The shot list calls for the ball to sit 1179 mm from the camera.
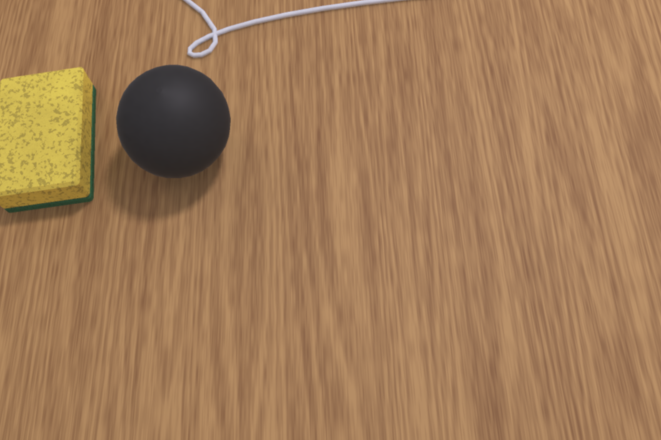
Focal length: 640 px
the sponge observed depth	391 mm
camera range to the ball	346 mm
